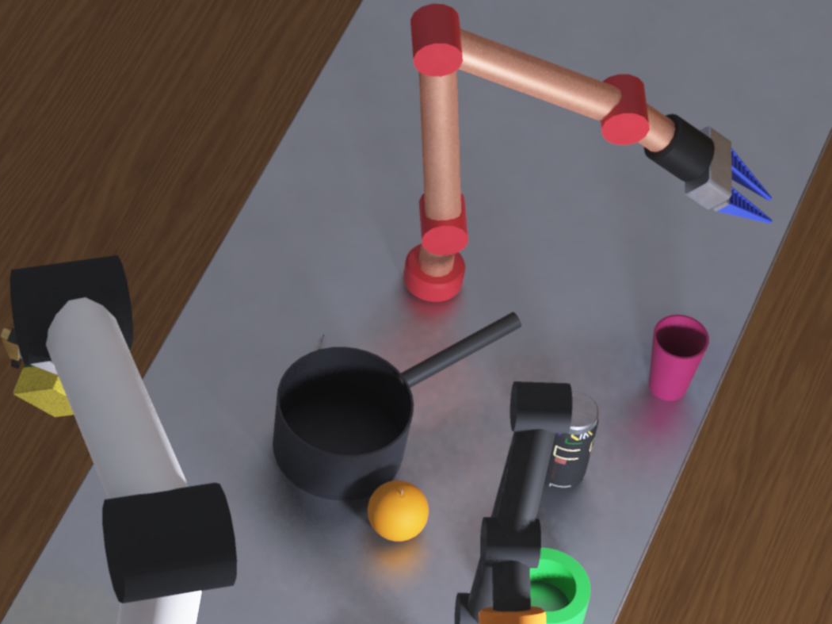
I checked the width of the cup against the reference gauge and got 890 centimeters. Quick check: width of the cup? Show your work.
890 centimeters can't be right, so I'll go by the picture.
Distance from the camera ~ 440.8 cm
Opposite edges: (651, 355), (700, 360)
Apparent span = sqrt((700 - 651)**2 + (360 - 355)**2) = 49 px
Focal length ~ 3510 px
Physical span = distance from the camera * apparent span / focal length = 440.8 * 49 / 3510 = 6.2 cm
